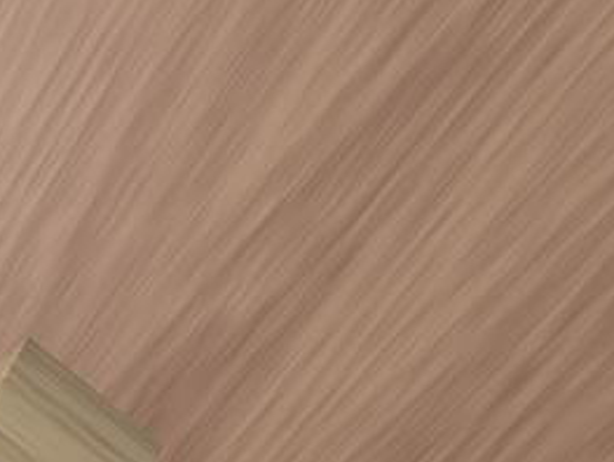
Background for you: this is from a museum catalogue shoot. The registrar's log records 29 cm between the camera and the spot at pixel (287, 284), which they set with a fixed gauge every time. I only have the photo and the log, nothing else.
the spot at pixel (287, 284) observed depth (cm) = 29
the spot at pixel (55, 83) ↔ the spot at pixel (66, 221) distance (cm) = 4.1
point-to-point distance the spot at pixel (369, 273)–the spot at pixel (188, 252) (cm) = 5.3
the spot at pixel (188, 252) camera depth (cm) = 28.7
